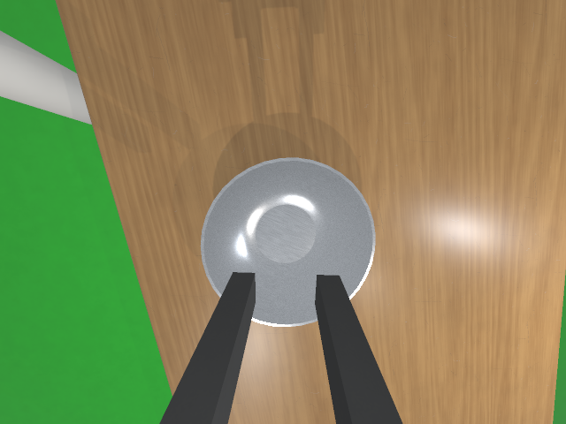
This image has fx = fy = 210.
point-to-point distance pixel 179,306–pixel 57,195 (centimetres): 121.1
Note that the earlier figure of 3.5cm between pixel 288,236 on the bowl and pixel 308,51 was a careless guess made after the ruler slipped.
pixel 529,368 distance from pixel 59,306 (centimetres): 174.8
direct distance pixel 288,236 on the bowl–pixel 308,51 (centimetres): 21.6
